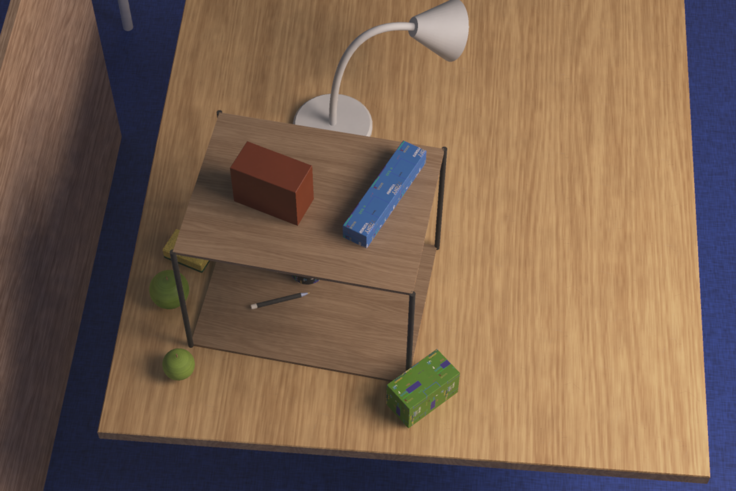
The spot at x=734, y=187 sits 3.8m from the camera.
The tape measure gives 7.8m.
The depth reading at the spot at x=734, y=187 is 7.8m.
